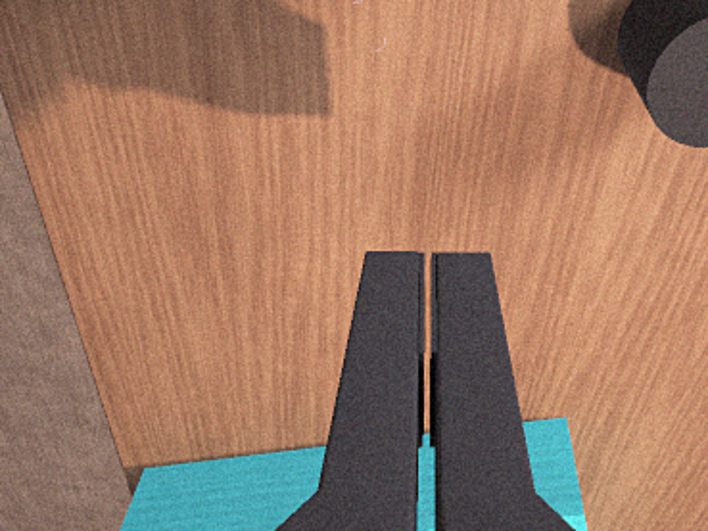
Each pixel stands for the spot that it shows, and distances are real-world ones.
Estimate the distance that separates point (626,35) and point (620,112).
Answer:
25 mm
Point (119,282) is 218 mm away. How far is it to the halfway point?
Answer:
109 mm
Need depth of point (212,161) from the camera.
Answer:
183 mm
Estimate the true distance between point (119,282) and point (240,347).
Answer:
45 mm
